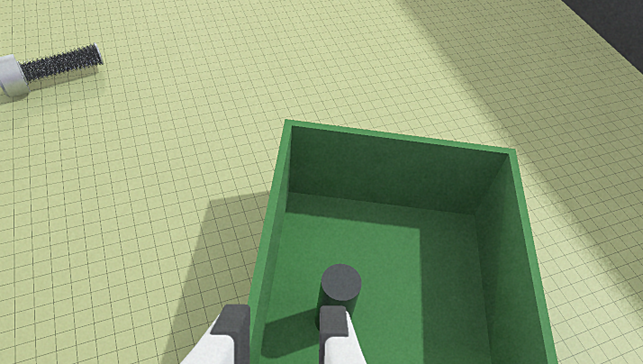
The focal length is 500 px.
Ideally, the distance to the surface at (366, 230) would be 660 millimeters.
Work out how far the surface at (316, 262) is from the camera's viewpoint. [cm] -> 33.4 cm
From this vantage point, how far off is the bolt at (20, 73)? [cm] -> 39.3 cm
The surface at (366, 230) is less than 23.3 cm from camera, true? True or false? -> false
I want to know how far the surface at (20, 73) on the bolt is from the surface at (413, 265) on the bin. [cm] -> 33.2 cm
